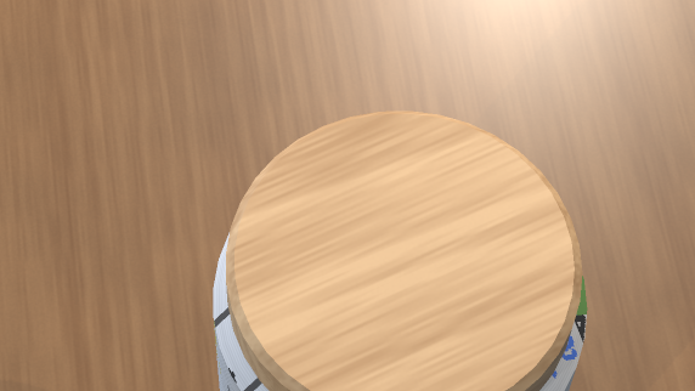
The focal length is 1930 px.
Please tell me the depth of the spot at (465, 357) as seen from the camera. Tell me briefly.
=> Roughly 41.7 cm.
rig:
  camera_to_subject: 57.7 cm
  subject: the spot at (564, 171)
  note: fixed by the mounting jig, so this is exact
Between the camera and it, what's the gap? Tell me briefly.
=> Depth: 57.7 cm.
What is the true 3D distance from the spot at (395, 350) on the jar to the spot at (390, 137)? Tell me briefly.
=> Straight line: 5.3 cm.
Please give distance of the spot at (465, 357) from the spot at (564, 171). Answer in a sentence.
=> It comes to 16.9 cm.
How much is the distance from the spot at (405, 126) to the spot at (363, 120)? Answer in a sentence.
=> I get 1 cm.
